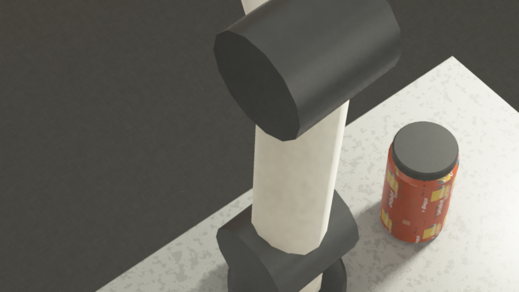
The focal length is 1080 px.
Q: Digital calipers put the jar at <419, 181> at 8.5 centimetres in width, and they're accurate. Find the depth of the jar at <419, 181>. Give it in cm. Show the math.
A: Actual size: about 8.5 cm (as stated)
Endpoints: (385, 177), (453, 186)
Size in the image = sqrt((453 - 385)^2 + (186 - 177)^2) = 69 px
Distance = focal length * actual size / size in the image = 1080 * 8.5 / 69 = 133.0 cm
